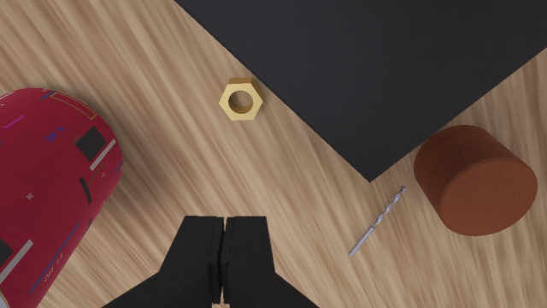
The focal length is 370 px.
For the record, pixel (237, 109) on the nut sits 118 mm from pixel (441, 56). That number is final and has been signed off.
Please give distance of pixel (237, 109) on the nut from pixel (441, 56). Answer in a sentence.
The 3D distance between pixel (237, 109) on the nut and pixel (441, 56) comes to 118 mm.
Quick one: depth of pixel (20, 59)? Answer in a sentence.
The depth of pixel (20, 59) is 185 mm.
